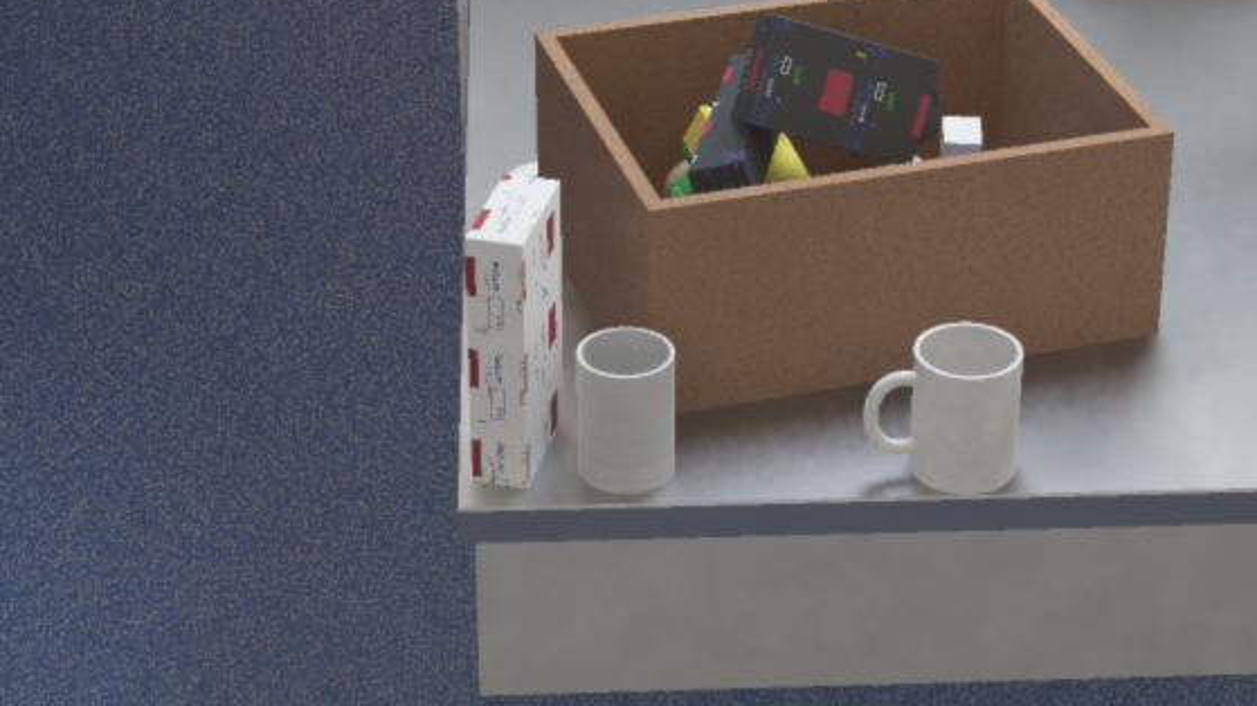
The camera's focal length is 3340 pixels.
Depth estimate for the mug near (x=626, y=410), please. Its depth is about 2.28 meters.
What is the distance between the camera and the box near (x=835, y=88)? Looks like 2.43 meters.
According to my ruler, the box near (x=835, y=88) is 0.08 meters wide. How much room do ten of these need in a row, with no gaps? That would be 0.8 meters.
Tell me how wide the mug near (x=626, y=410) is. 0.06 meters
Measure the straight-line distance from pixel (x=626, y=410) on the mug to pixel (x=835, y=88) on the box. It comes to 0.31 meters.
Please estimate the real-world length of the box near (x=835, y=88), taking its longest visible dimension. 0.14 meters end to end.
